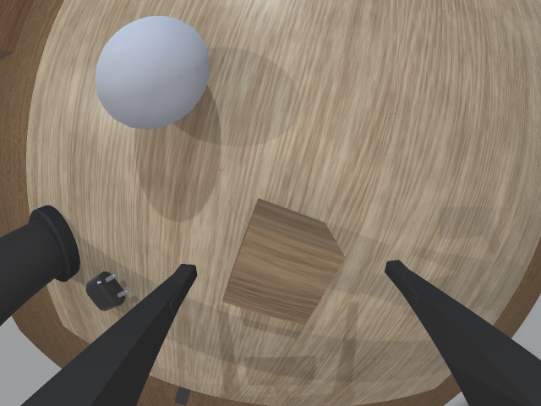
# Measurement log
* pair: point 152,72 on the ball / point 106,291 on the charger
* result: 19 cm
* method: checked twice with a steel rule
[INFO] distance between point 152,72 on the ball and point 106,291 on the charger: 19 cm
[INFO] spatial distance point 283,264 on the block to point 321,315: 10.8 cm
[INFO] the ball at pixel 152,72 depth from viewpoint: 7.1 cm
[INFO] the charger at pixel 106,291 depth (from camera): 15.1 cm
